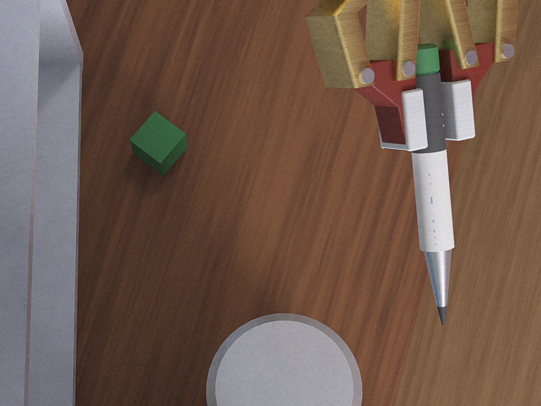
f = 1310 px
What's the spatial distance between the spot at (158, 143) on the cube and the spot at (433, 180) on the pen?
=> 30.8 cm.
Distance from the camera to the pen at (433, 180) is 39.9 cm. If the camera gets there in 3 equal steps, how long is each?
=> 13.3 cm.
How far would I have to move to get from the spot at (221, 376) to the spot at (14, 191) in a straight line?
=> 11.6 cm.
